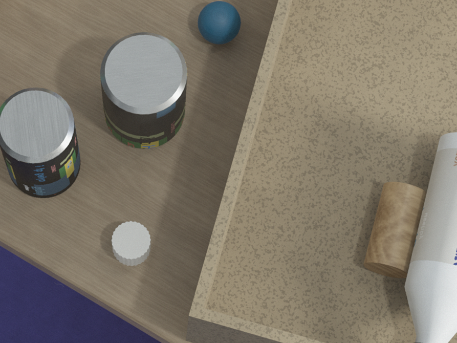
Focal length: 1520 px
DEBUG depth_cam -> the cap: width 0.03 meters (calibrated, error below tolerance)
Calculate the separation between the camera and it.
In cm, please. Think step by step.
True size ≈ 3.0 cm (from the question)
Opposite edges: (112, 243), (150, 243)
Size in pixels = 150 - 112 = 38 px
Depth = focal length × true size / size in pixels = 1520 × 3.0 / 38 = 120.0 cm
